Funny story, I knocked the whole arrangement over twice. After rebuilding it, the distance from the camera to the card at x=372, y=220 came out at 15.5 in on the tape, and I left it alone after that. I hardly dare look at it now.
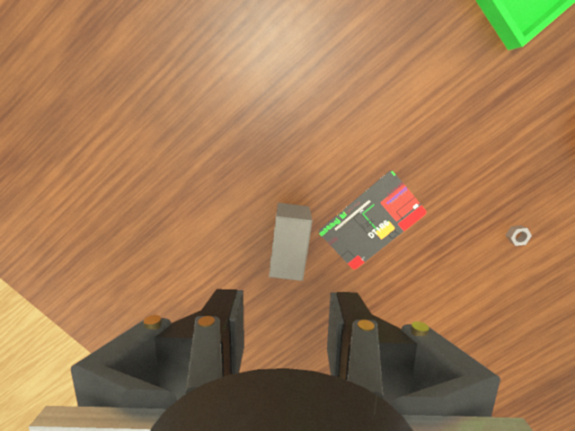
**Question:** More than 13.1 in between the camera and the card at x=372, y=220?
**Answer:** yes

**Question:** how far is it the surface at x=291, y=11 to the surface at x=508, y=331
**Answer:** 18.3 in

